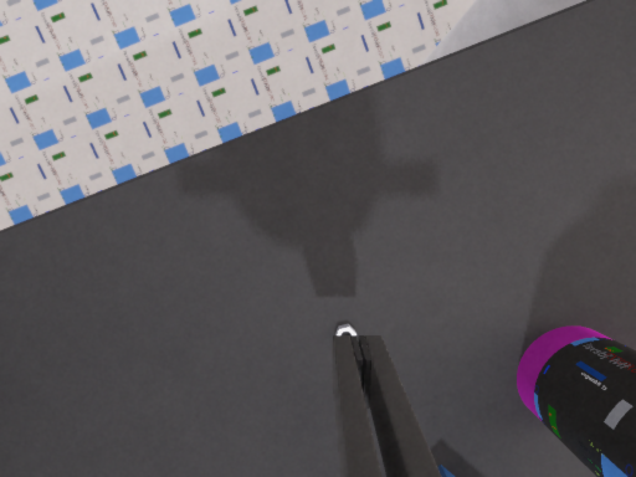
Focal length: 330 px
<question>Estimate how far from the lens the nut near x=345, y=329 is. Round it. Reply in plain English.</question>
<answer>The nut near x=345, y=329 has a depth from the camera of 7 in.</answer>
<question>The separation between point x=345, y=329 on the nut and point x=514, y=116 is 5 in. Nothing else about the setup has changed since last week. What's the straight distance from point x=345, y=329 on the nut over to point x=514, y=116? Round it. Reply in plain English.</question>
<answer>From point x=345, y=329 on the nut to point x=514, y=116 it is 5 in.</answer>
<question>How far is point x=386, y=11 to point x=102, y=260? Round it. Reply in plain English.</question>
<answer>A straight line from point x=386, y=11 to point x=102, y=260 would be 41 in long.</answer>
